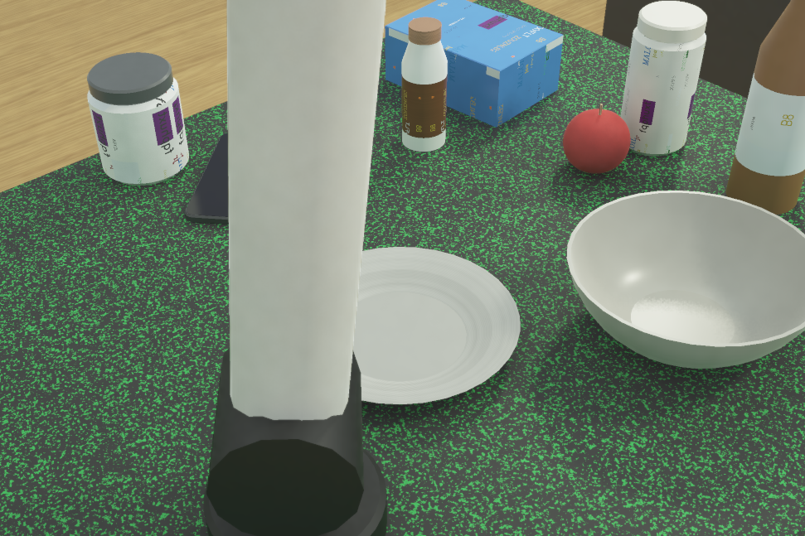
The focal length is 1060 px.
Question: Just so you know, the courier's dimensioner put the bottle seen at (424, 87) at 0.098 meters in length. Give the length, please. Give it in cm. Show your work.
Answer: Real size ≈ 9.8 cm (given)
Answer: 9.8 cm
